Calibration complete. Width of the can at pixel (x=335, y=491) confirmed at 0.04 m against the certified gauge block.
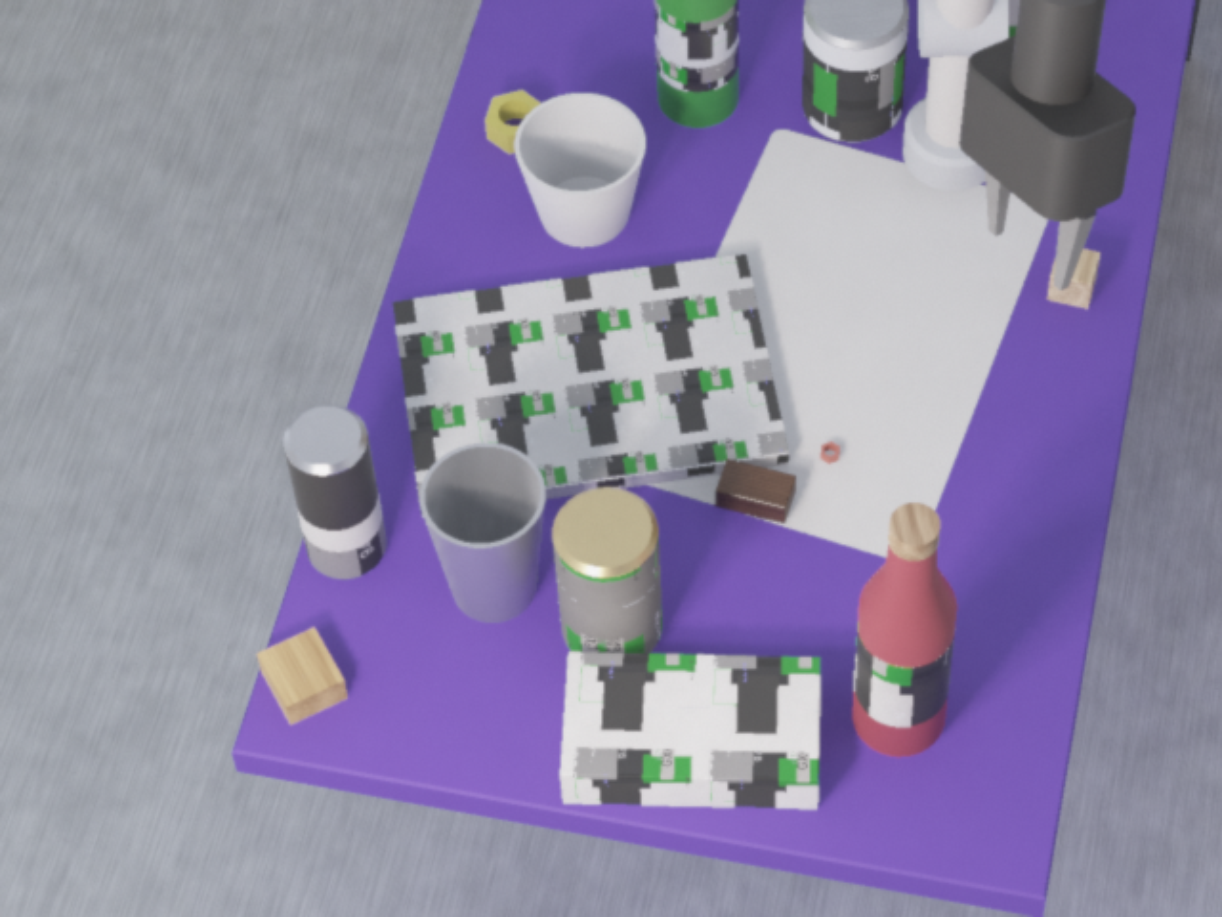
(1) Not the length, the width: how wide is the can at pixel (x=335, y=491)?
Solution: 0.04 m
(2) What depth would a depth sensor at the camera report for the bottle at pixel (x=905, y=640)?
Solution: 1.51 m
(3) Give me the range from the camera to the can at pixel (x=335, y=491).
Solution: 1.58 m
